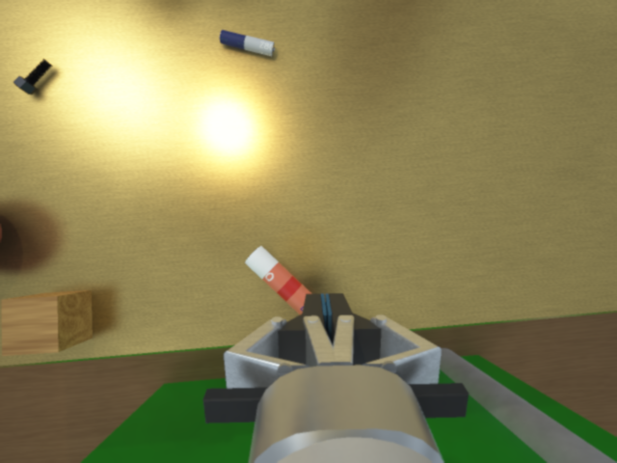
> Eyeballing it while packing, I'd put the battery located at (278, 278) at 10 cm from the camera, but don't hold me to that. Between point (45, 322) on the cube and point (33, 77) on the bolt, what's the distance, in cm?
19.4 cm.
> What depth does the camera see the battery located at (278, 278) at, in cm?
25.9 cm.
